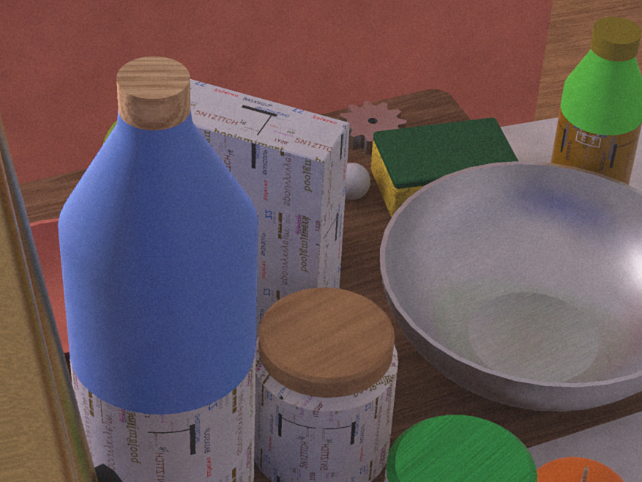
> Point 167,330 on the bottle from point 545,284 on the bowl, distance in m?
Straight line: 0.394 meters.
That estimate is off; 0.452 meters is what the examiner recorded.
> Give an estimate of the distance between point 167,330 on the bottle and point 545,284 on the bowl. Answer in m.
According to the information above, 0.452 meters.
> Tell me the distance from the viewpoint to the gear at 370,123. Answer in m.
1.314 meters from the camera.
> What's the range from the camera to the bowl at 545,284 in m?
1.187 meters.
